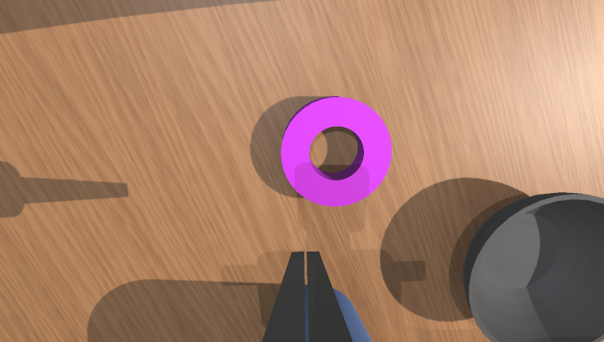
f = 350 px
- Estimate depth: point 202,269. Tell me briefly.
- The camera is separated from point 202,269 by 9.4 inches.
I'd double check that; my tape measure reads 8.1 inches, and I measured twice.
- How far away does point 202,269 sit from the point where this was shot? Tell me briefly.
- The camera is separated from point 202,269 by 8.1 inches.
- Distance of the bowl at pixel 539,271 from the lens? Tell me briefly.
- Relative to the camera, the bowl at pixel 539,271 sits at a depth of 8.2 inches.
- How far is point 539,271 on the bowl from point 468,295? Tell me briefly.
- The Euclidean distance from point 539,271 on the bowl to point 468,295 measures 2.6 inches.
